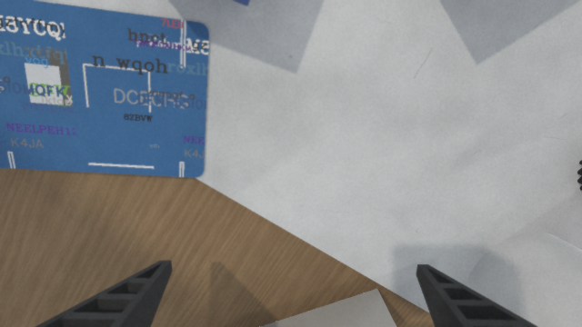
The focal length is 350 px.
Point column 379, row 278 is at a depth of 16.7 cm.
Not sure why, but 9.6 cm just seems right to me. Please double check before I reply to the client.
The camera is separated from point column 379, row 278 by 16.7 cm.
